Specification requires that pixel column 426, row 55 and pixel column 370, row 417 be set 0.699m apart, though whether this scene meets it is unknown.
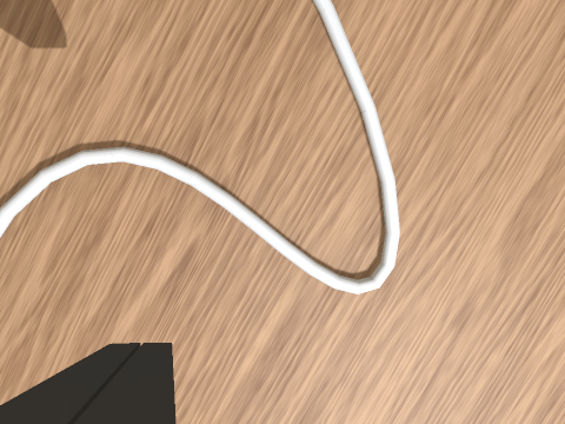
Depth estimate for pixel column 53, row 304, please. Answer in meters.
Somewhere near 0.237m.
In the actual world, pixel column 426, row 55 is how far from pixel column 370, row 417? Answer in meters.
I get 0.182m.
